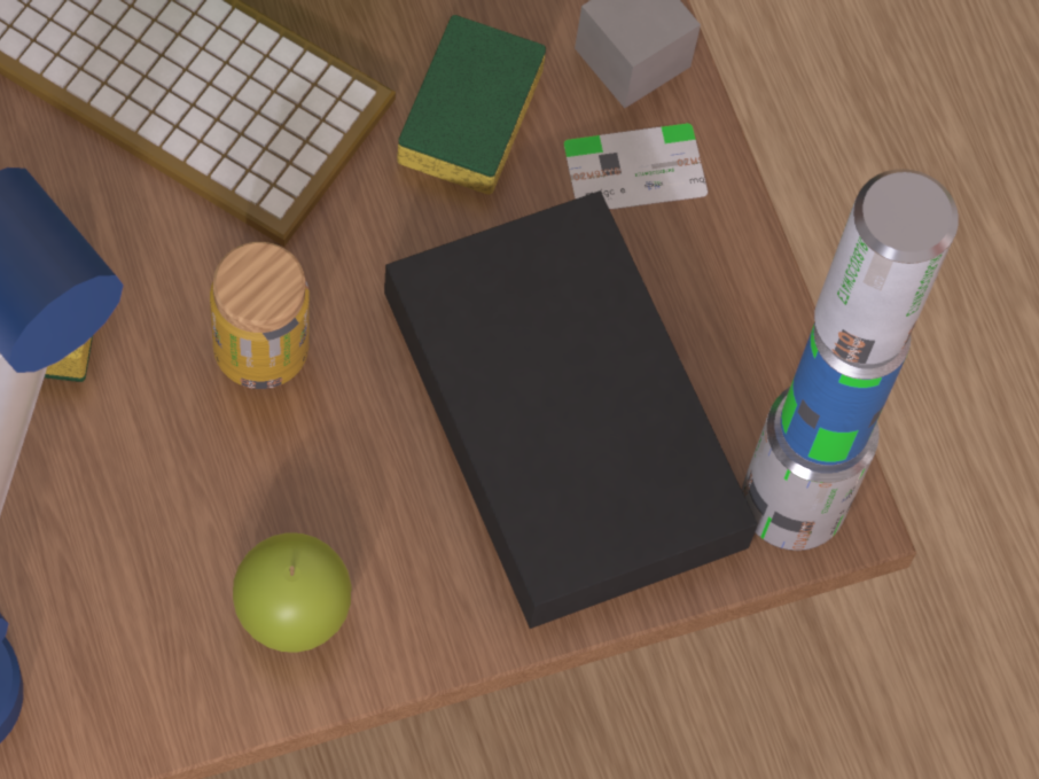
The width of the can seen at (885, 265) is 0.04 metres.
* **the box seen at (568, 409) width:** 0.12 metres
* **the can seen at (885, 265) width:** 0.04 metres
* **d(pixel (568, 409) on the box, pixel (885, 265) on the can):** 0.29 metres
